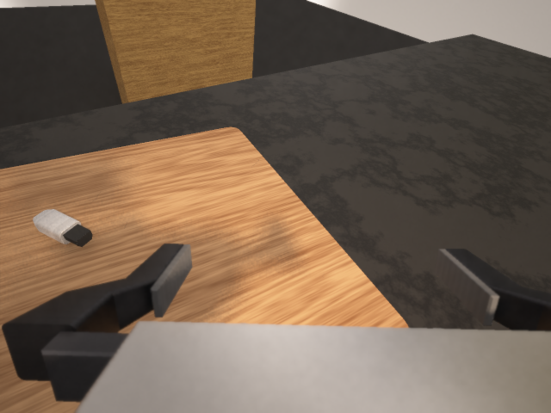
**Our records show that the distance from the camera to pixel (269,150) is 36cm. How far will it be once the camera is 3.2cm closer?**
32.8cm

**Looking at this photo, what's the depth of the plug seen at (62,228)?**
22.8cm

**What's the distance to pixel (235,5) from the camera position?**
177.5cm

